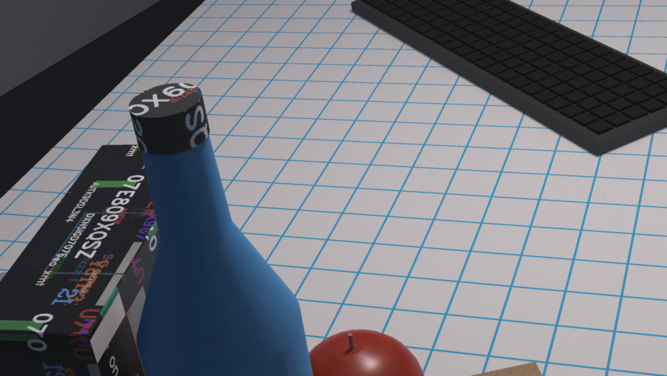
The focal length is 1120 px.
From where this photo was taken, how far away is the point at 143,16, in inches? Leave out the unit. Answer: 151.9
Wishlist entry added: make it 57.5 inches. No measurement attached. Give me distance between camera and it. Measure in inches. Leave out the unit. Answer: 151.9
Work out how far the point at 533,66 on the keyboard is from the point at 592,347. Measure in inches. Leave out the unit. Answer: 15.7
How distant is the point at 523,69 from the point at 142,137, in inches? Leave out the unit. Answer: 26.6
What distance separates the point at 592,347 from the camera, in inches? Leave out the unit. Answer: 29.1
